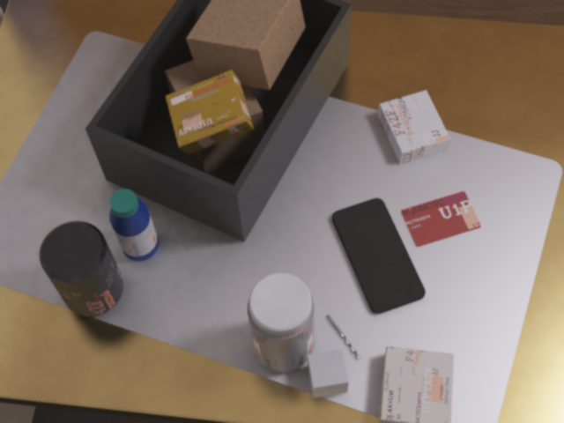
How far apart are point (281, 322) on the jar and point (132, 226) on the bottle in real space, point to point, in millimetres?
222mm
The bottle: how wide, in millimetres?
44mm
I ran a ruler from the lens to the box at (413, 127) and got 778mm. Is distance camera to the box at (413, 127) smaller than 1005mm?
yes
